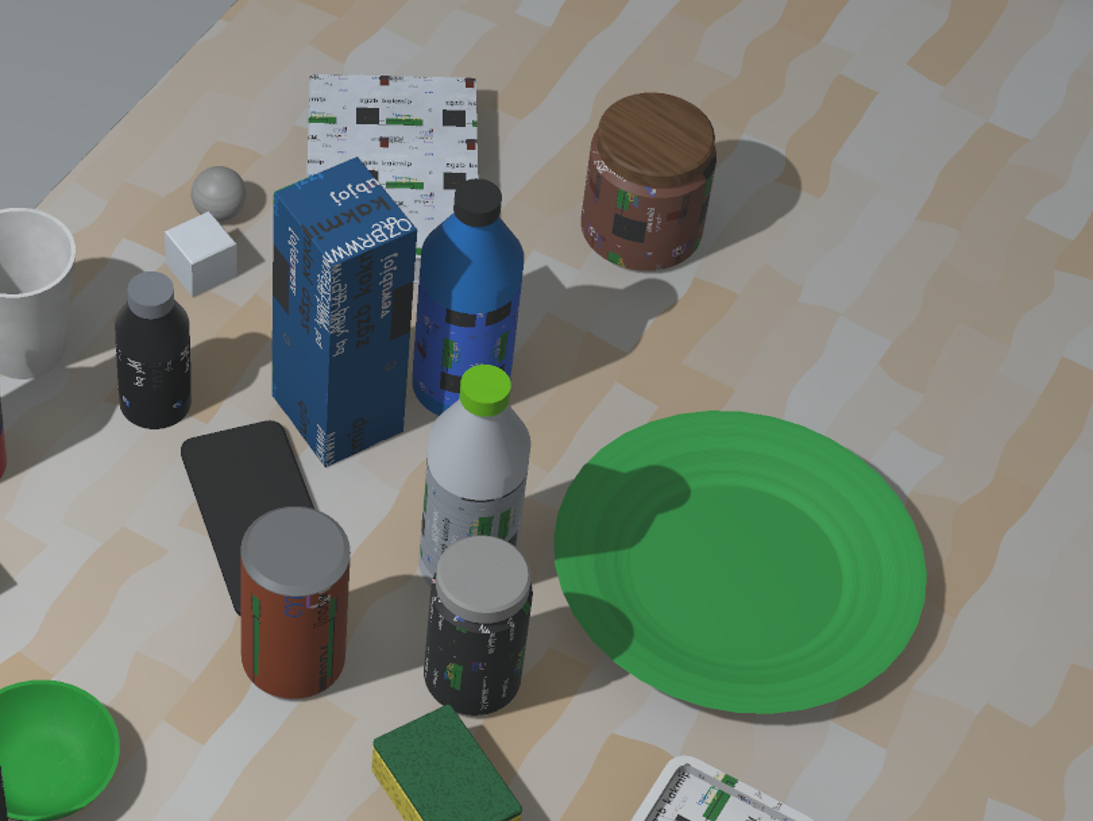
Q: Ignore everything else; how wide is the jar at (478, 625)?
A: It's about 6 cm across.
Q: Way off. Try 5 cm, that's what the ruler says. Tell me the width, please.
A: 5 cm
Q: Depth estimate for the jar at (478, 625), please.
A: Depth: 138 cm.
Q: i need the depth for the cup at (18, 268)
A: The camera is 159 cm from the cup at (18, 268).
